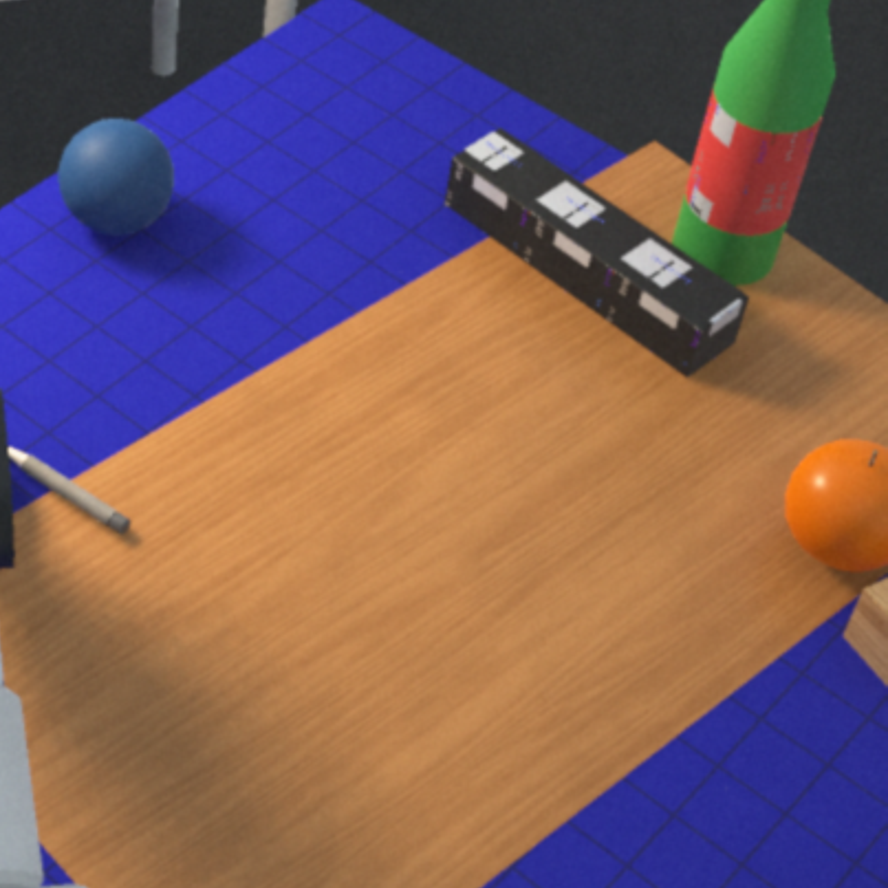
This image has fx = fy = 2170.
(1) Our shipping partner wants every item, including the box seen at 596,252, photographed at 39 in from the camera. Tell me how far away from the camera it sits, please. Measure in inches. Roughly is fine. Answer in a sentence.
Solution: It's about 48 in away.
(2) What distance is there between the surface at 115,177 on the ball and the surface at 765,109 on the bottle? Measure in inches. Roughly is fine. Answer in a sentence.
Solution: That's roughly 14 in.
